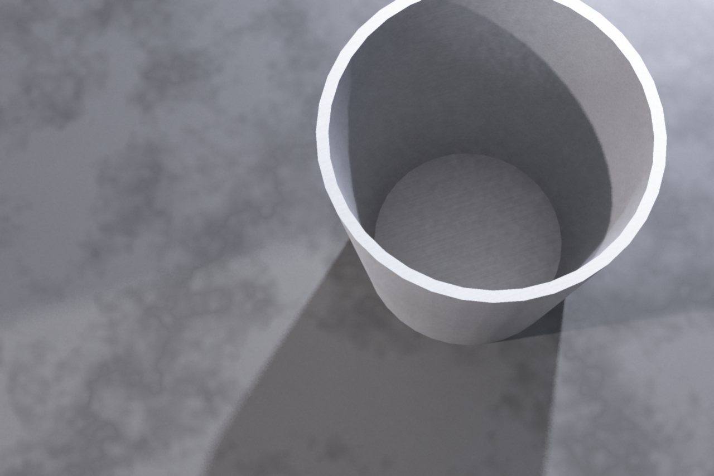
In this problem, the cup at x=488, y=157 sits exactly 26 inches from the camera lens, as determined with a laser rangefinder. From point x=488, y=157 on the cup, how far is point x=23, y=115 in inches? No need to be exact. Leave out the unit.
7
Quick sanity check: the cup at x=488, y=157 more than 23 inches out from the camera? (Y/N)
Y
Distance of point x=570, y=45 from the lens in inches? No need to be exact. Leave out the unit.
23
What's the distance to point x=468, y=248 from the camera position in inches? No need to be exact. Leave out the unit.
26
